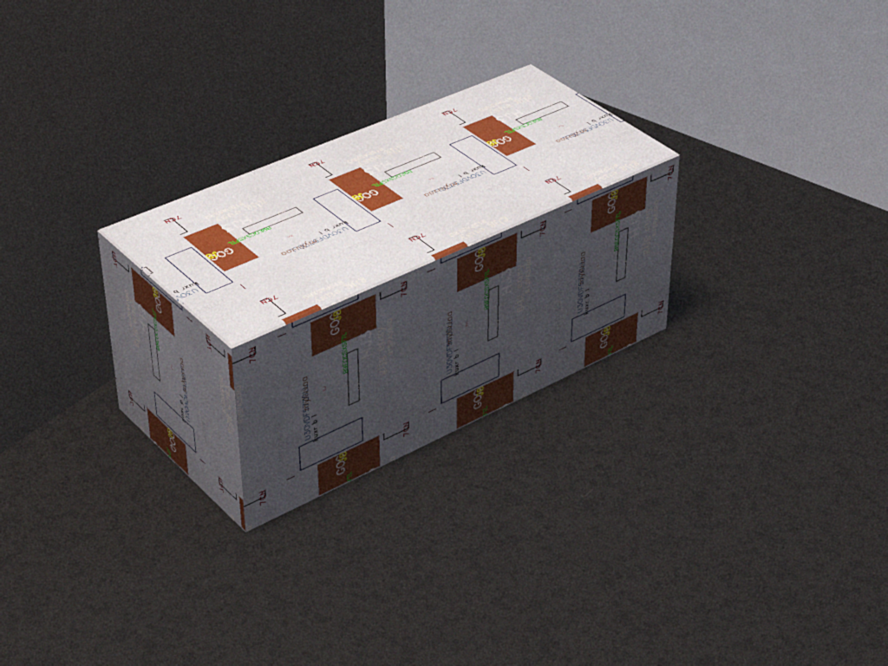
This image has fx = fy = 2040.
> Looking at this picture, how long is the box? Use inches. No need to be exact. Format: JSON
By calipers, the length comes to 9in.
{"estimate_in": 9}
